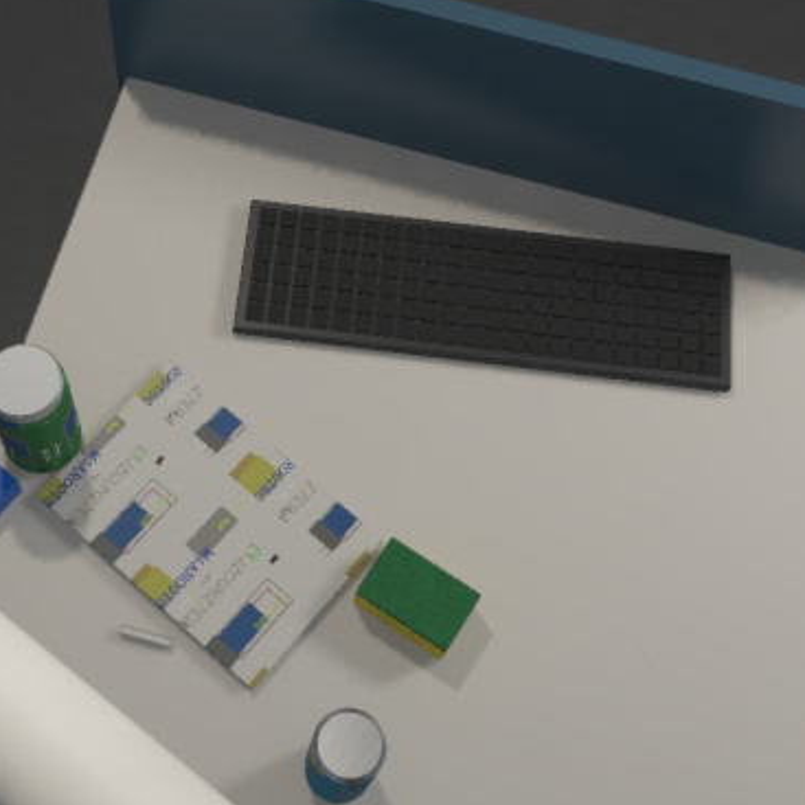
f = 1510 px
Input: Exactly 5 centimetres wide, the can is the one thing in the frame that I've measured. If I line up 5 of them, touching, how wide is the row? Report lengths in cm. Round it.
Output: 25 centimetres.
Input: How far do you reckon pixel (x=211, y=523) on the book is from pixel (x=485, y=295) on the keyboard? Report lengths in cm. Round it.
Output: 33 centimetres.
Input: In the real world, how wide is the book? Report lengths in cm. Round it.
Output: 17 centimetres.
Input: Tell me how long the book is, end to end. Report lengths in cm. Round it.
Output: 24 centimetres.
